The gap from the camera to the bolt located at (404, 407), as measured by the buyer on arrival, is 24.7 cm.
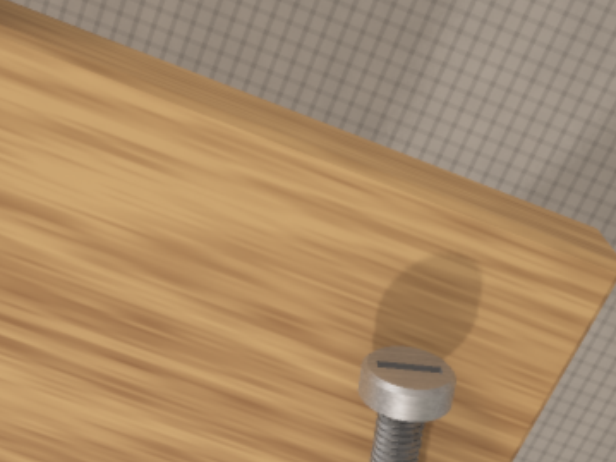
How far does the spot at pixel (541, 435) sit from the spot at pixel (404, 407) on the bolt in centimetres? 95
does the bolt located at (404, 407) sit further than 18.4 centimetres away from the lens yes
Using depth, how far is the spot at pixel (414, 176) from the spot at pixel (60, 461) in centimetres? 13.7
